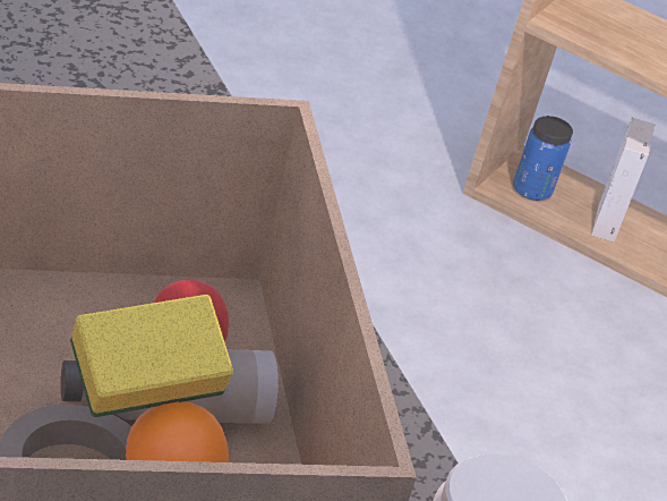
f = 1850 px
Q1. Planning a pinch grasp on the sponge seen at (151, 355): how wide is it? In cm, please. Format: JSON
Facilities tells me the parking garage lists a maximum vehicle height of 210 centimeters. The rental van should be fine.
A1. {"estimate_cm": 7}

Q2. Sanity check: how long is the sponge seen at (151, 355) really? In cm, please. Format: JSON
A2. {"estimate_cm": 10}

